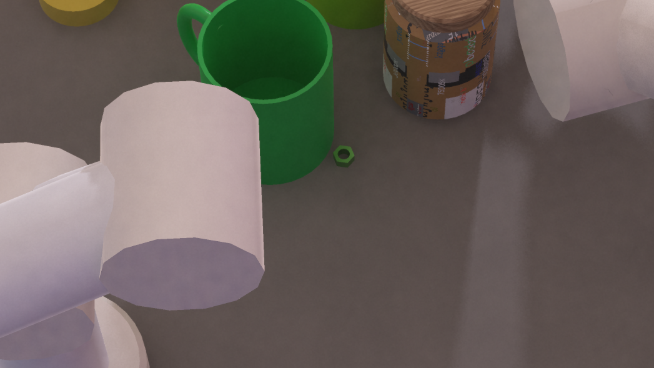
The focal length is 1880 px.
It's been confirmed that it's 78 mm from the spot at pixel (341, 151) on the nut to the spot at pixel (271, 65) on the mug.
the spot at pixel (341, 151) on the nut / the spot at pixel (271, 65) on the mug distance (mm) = 78
